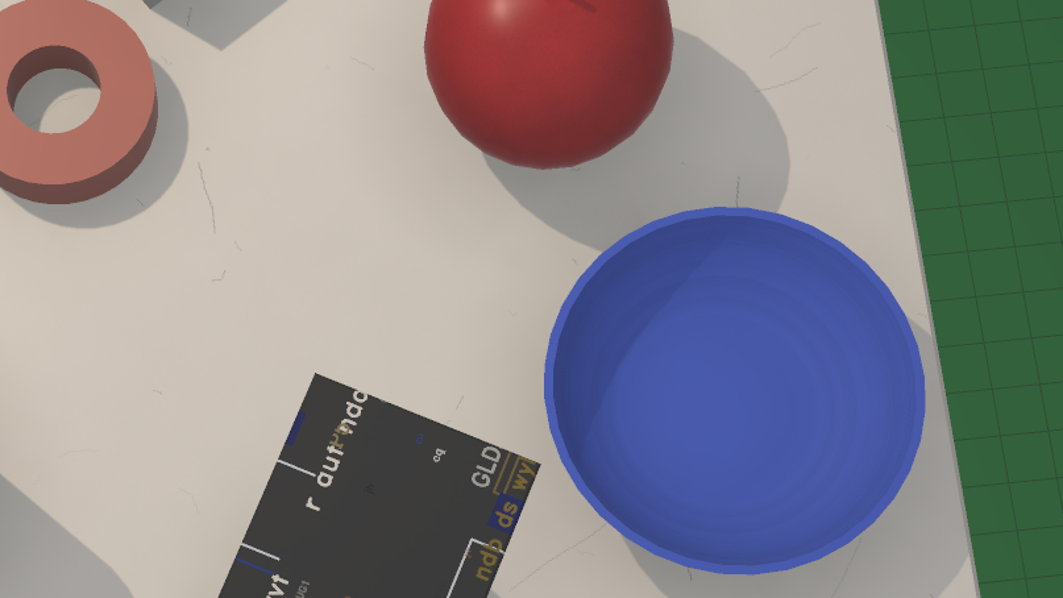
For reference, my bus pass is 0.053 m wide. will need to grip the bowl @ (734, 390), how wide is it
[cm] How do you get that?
Distance from the camera ~ 71.9 cm
Edge pixels: (544, 390), (924, 390)
Size in the image = 924 - 544 = 380 px
Focal length ~ 2210 px
Real size = distance from the camera * size in the image / focal length = 71.9 * 380 / 2210 = 12.4 cm
